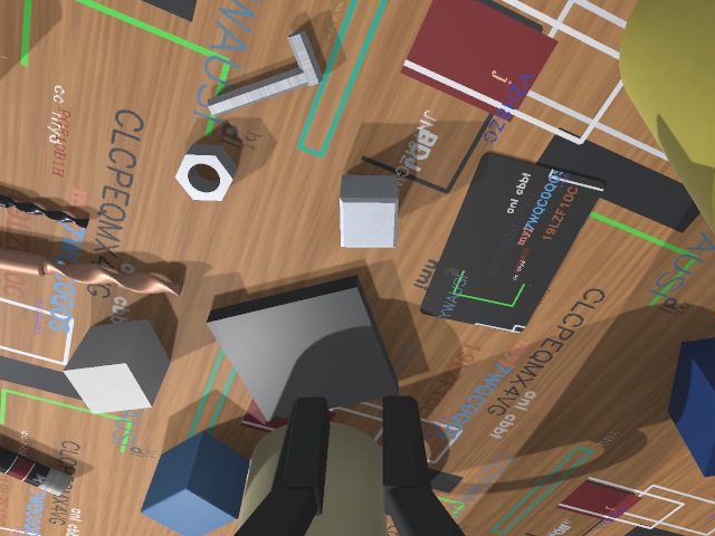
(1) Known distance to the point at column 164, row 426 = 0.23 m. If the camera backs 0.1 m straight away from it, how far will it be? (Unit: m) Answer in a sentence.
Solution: That would be 0.33 m.
